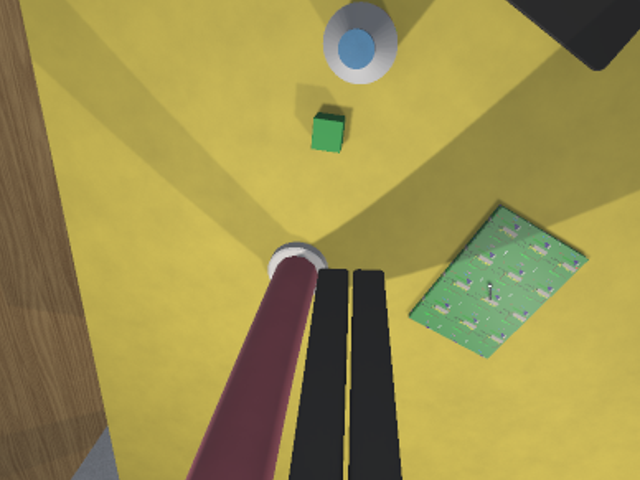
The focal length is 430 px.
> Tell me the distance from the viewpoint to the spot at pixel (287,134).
571 millimeters from the camera.
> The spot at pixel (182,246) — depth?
Approximately 680 millimeters.
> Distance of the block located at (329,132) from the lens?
I'd estimate 526 millimeters.
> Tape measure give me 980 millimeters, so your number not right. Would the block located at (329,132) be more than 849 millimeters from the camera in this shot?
yes
